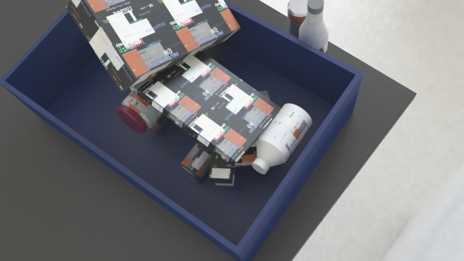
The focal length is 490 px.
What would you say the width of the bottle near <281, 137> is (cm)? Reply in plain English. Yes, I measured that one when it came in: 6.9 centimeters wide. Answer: 6.9 centimeters
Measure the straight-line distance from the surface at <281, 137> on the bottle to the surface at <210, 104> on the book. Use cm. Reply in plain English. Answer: It comes to 15.6 centimeters.
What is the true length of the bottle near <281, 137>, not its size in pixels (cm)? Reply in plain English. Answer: 15.7 centimeters.
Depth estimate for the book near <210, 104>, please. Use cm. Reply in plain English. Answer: Depth: 98.3 centimeters.
